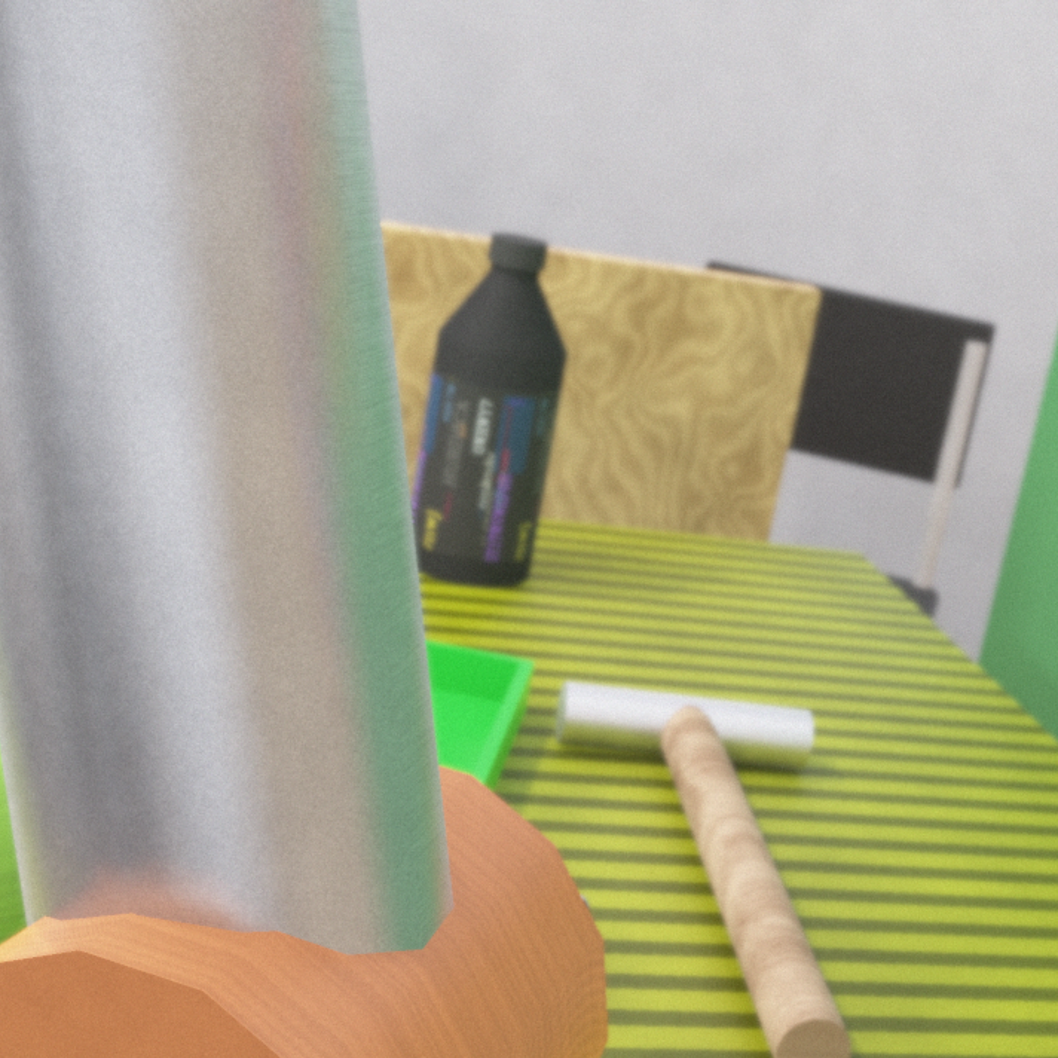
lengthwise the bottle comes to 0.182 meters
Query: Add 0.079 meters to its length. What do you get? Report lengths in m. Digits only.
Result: 0.261
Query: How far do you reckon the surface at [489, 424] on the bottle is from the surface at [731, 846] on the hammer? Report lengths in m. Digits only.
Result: 0.355
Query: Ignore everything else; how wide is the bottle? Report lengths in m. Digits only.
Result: 0.067
